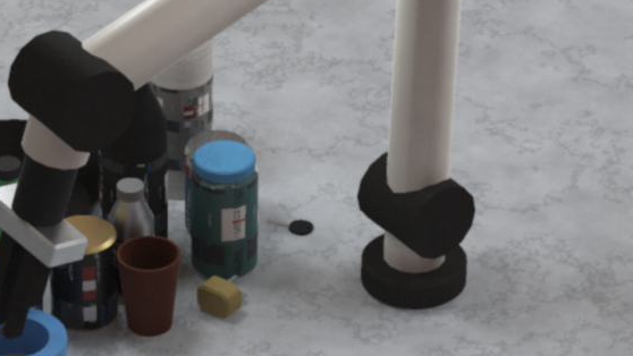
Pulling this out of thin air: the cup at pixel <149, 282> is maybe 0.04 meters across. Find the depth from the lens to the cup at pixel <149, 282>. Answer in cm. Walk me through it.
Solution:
Real size ≈ 5.9 cm
Opposite edges: (121, 286), (176, 286)
Size in pixels = 176 − 121 = 55 px
Focal length ≈ 3670 px
Distance from the camera = focal length × real size / size in pixels = 3670 × 5.9 / 55 = 393.7 cm
